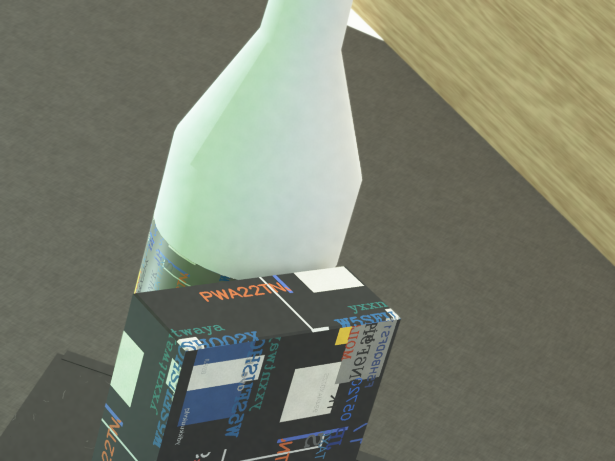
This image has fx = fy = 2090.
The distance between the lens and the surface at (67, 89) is 4799 mm.
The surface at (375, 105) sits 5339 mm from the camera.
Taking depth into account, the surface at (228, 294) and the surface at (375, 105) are 4559 mm apart.
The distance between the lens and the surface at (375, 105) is 5339 mm.
